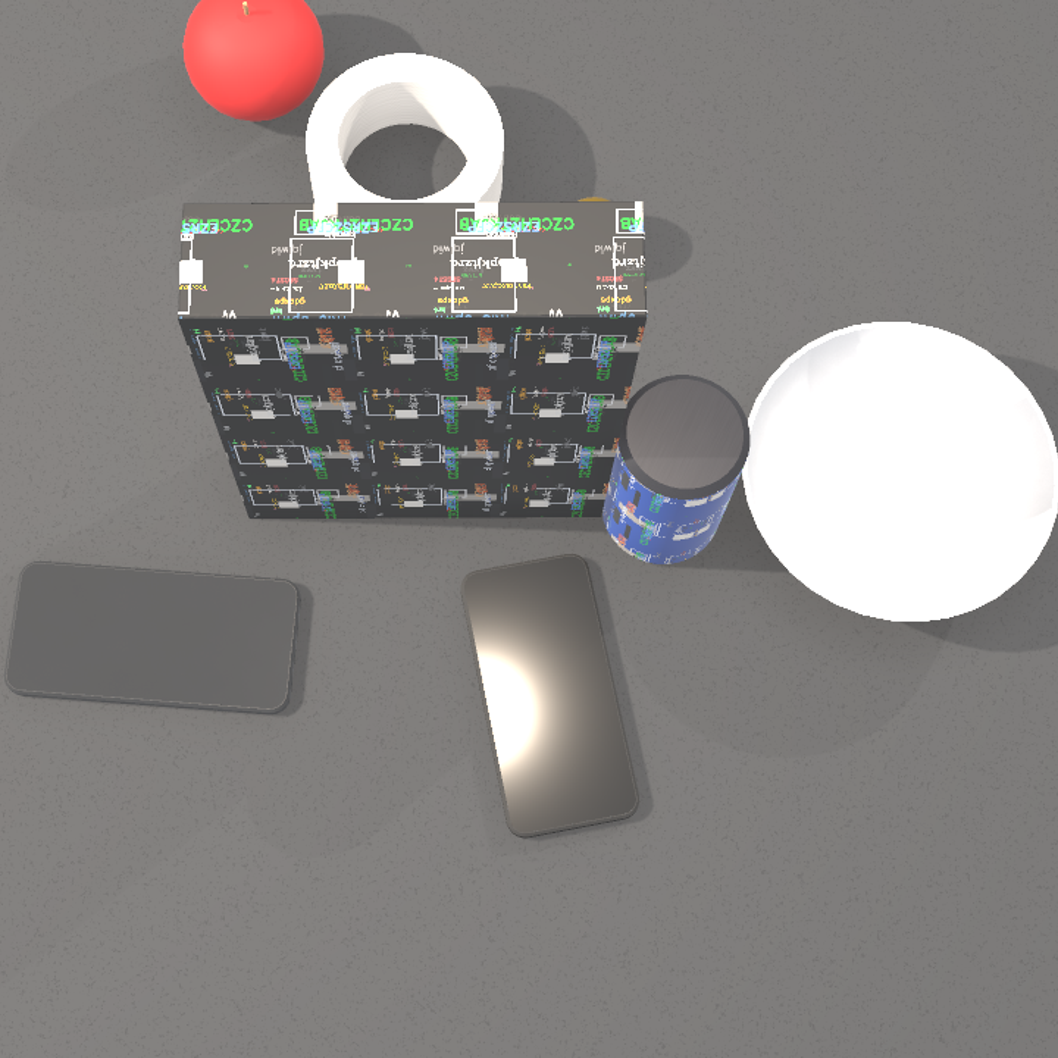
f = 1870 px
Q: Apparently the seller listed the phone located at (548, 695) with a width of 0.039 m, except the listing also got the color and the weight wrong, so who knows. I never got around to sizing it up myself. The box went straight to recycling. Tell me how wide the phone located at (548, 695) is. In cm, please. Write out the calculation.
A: Depth ~ 100.2 cm
Edge pixels: (483, 708), (613, 682)
Size in the image = sqrt((613 - 483)**2 + (708 - 682)**2) = 133 px
True size = depth * size in the image / focal length = 100.2 * 133 / 1870 = 7.1 cm
